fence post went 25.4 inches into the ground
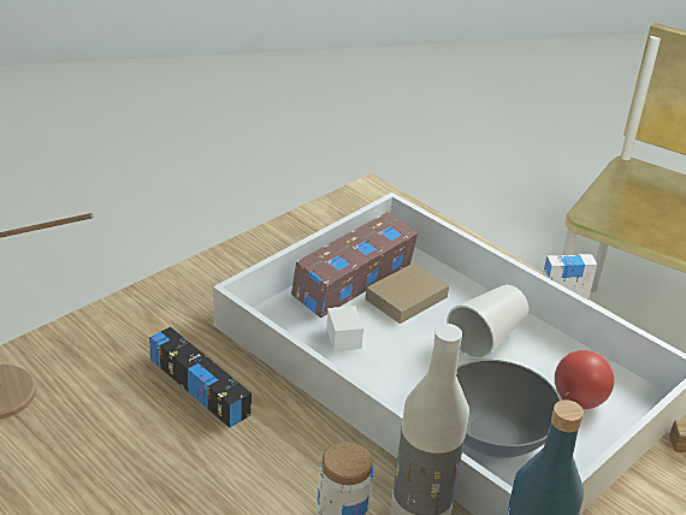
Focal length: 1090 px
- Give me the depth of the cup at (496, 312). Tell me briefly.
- Close to 62.9 inches.
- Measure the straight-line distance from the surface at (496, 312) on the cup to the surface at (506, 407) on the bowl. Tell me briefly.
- About 5.7 inches, straight-line.
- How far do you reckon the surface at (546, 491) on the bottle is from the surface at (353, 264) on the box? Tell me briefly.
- 24.4 inches or so.
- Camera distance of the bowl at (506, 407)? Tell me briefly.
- Roughly 60.4 inches.
